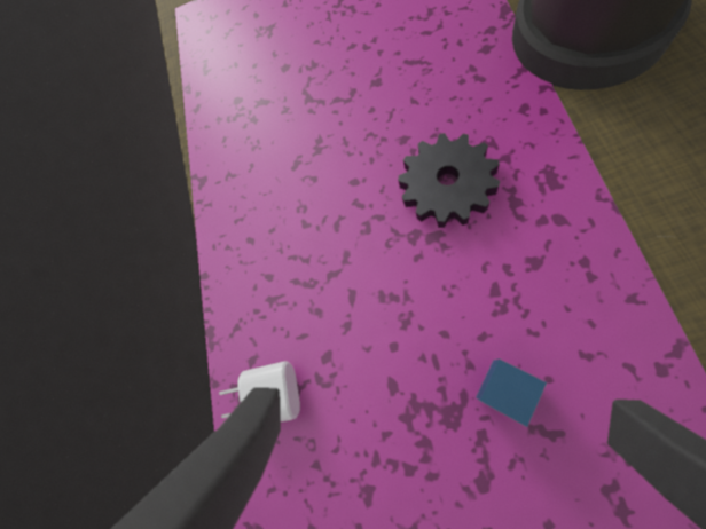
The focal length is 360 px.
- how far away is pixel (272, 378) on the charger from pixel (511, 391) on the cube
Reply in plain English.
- Roughly 121 millimeters in a straight line.
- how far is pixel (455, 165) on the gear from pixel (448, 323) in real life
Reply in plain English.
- The distance is about 93 millimeters.
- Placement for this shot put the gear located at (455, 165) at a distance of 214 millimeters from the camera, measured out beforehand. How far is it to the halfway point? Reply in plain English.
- It works out to 107 millimeters.
